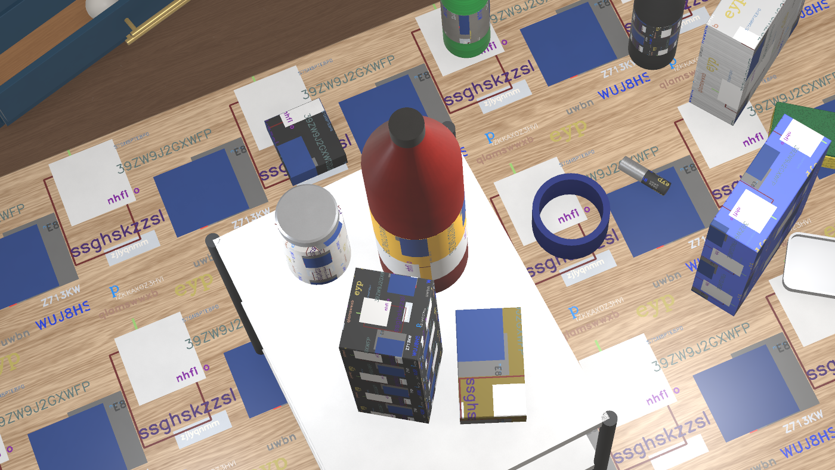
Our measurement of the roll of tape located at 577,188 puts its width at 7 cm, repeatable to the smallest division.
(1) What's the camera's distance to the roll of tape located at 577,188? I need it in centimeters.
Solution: Roughly 167 cm
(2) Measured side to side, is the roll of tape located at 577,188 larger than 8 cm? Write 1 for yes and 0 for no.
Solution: 0
